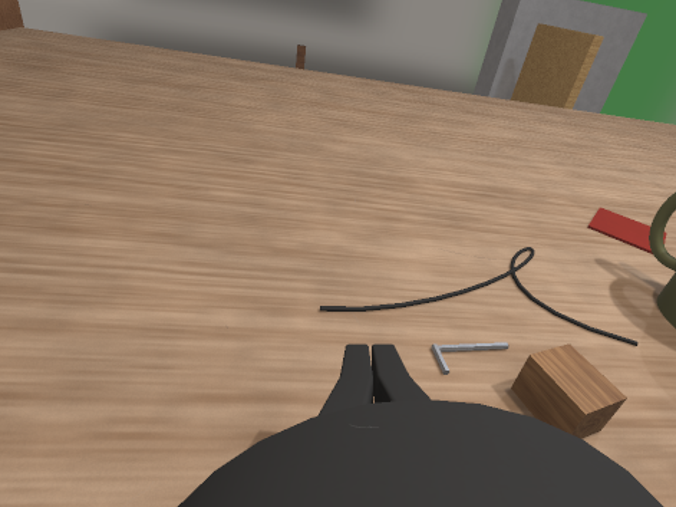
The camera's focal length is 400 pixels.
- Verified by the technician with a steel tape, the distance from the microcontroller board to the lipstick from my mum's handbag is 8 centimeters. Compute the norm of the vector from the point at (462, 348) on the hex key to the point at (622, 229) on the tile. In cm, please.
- 30 cm
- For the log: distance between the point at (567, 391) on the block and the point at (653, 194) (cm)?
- 49.1 cm
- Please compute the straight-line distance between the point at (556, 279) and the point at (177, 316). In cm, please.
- 28.7 cm
